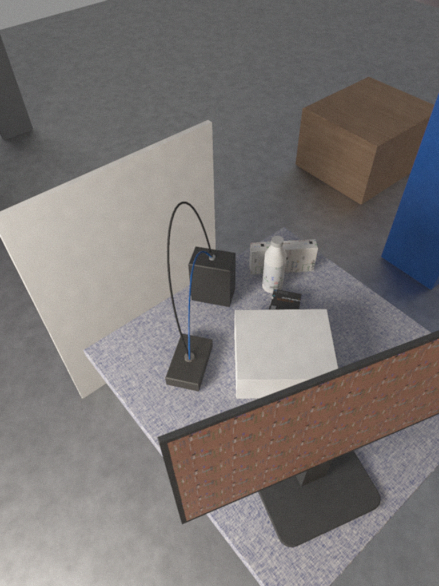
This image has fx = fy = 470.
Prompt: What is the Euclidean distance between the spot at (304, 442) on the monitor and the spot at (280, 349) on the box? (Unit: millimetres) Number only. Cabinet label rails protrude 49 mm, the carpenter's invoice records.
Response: 359

